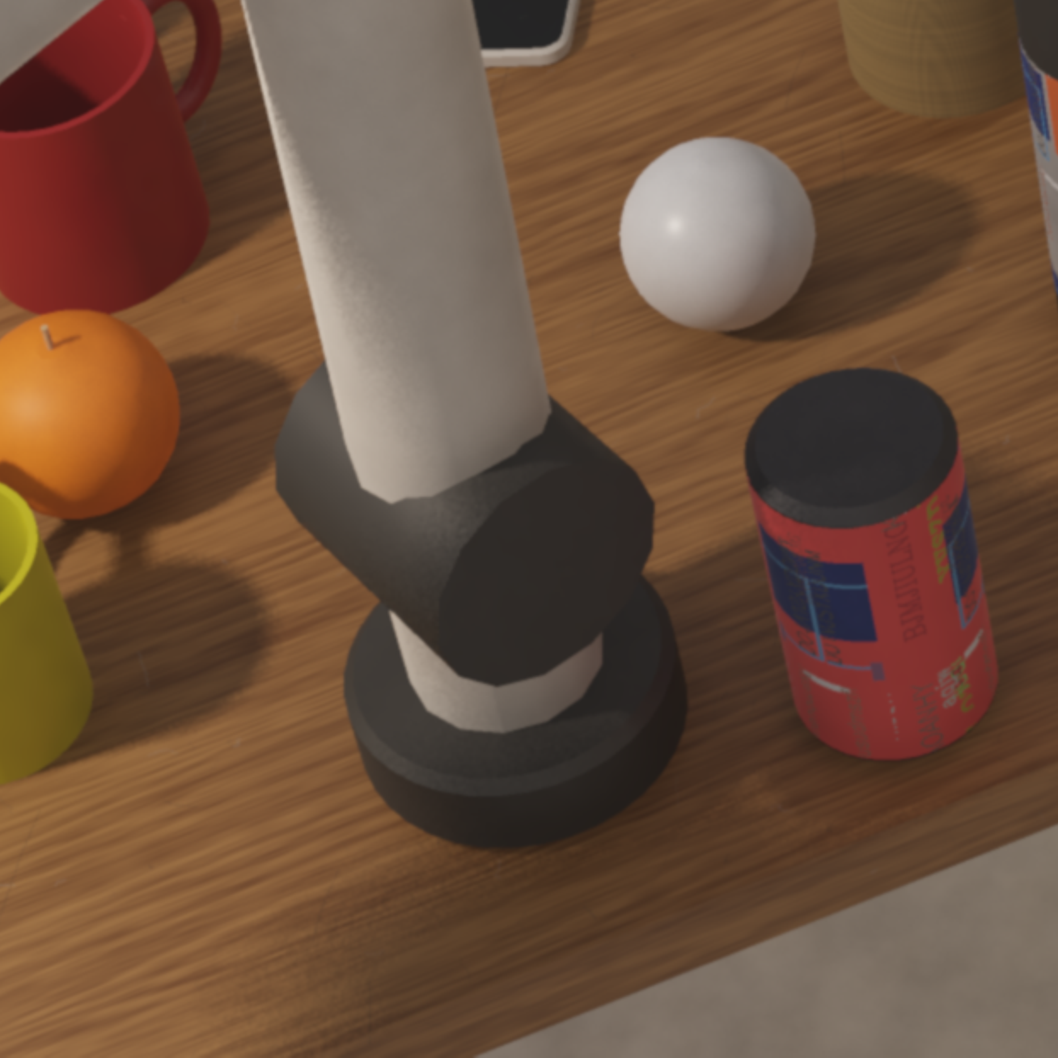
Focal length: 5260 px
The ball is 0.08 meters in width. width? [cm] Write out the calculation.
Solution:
True size = 8.0 cm (as stated)
No estimate is needed, so the answer is 8.0 cm.
